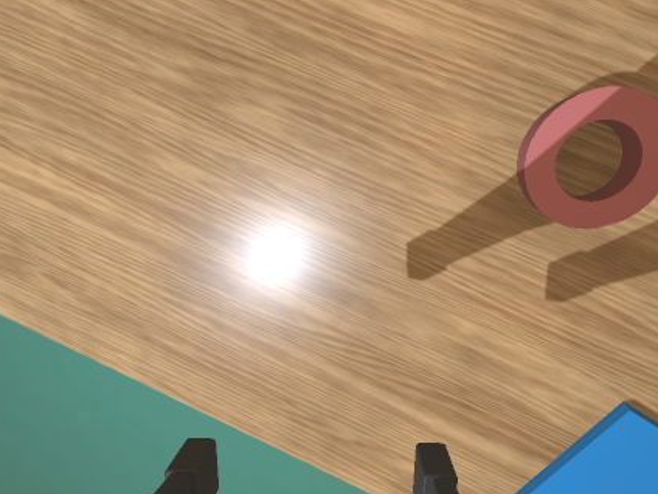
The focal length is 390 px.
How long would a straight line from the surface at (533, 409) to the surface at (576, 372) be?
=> 33 mm
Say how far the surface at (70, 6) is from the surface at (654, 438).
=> 380 mm
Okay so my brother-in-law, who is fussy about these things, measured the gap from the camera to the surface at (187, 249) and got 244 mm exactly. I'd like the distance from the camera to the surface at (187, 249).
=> 244 mm
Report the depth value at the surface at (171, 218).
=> 241 mm
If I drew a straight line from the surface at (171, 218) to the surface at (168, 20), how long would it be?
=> 100 mm
